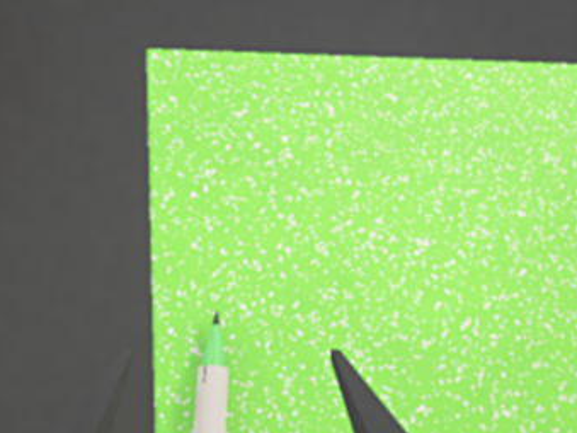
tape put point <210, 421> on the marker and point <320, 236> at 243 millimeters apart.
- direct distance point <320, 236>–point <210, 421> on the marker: 243 millimeters
